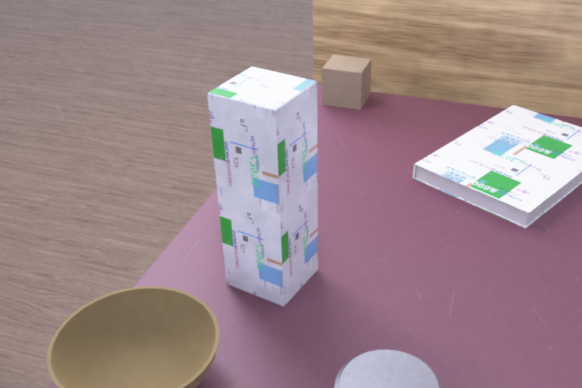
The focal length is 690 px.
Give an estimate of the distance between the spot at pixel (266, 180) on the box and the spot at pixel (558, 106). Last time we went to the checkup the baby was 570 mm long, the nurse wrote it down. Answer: about 654 mm
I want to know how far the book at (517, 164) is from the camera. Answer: about 842 mm
